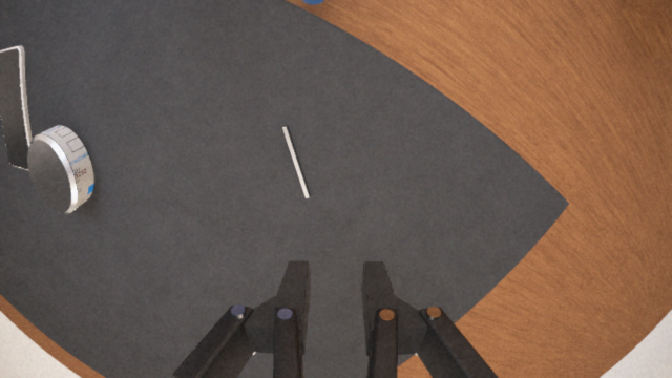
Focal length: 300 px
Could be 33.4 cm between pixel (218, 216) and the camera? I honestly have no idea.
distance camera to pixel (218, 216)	24 cm
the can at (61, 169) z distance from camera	18.5 cm
